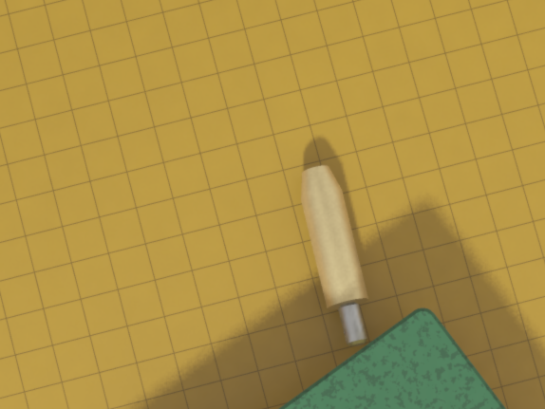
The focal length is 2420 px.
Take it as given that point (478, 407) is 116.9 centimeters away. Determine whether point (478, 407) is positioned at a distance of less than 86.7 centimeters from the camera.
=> no
